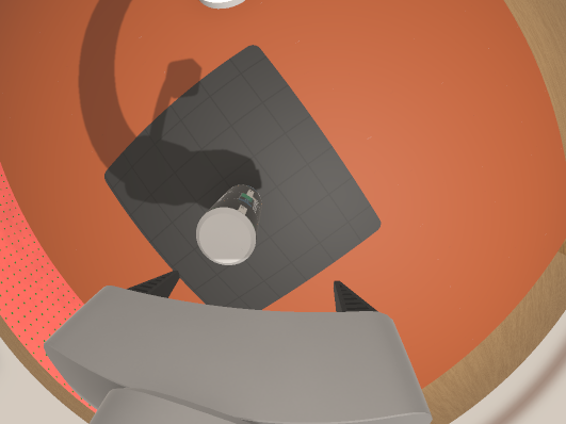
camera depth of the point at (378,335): 3 inches
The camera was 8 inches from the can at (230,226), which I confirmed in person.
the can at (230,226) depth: 8 inches
